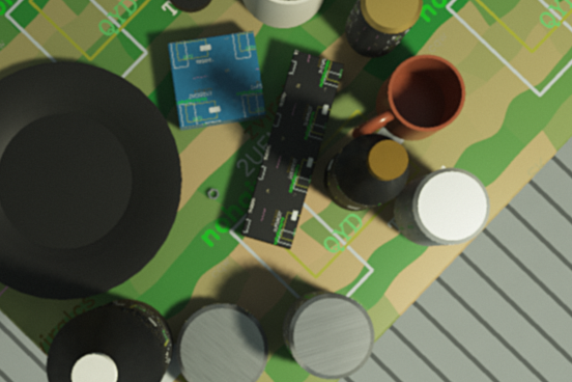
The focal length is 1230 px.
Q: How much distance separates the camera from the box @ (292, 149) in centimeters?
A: approx. 113 centimetres
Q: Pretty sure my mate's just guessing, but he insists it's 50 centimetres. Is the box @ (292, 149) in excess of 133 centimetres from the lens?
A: no
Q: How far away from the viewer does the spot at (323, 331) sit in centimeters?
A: approx. 105 centimetres
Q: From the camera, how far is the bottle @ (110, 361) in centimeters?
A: approx. 85 centimetres
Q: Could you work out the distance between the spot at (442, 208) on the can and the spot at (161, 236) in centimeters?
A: approx. 27 centimetres
